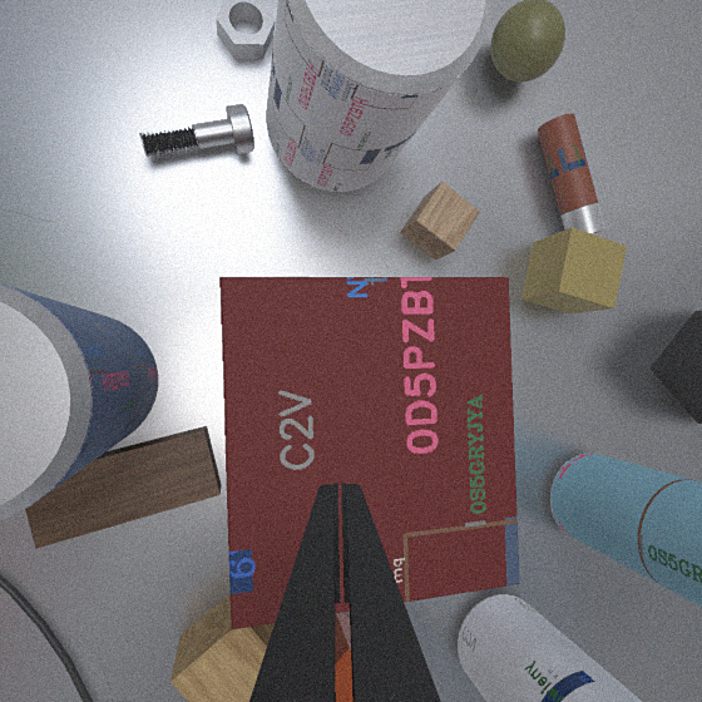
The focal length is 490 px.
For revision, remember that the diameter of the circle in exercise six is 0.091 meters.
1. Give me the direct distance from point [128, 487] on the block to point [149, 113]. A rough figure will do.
0.19 meters
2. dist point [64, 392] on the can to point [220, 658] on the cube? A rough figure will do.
0.15 meters
